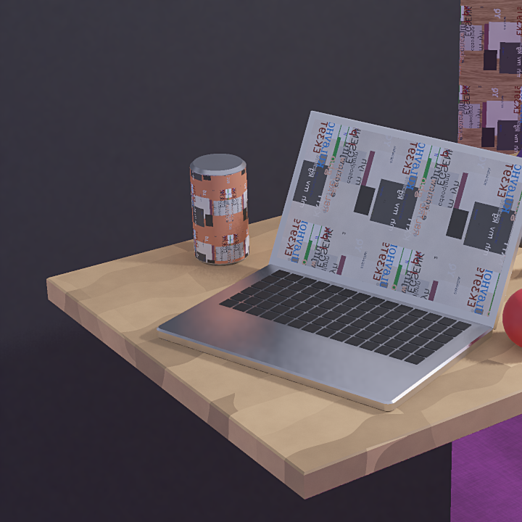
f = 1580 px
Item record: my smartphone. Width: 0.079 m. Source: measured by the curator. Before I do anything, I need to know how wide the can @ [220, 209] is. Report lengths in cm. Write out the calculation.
Distance from the camera ~ 187.6 cm
Opposite edges: (192, 210), (247, 208)
Size in pixels = sqrt((247 - 192)**2 + (210 - 208)**2) = 55 px
True size = distance from the camera * size in pixels / focal length = 187.6 * 55 / 1580 = 6.5 cm
